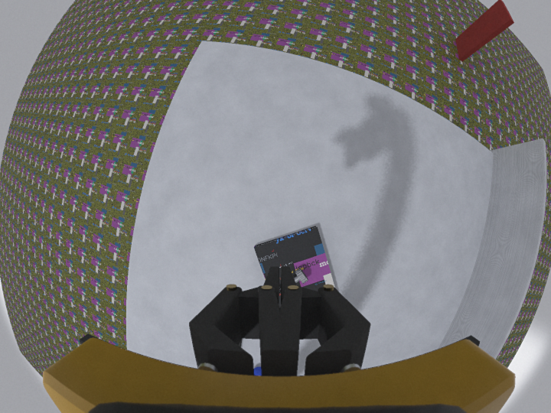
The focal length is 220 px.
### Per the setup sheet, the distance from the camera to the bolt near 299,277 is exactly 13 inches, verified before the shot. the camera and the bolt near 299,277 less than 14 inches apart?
yep

